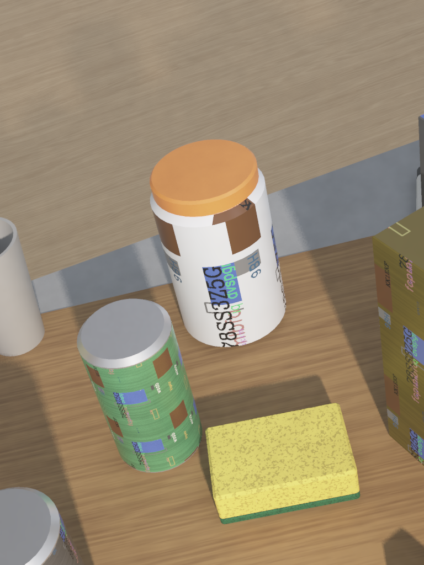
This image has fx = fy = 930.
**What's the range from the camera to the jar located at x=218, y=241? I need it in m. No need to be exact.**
0.69m

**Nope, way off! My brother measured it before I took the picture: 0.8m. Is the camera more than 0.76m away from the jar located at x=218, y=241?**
yes

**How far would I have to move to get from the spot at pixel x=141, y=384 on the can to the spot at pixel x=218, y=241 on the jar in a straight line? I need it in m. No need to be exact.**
0.15m

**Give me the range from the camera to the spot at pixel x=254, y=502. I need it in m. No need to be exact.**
0.73m

